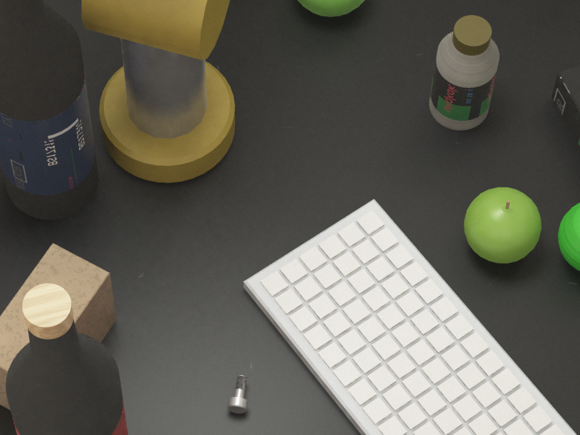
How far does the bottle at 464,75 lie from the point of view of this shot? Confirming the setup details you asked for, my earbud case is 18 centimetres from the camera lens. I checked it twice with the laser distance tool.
149 centimetres
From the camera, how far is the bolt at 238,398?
141 centimetres
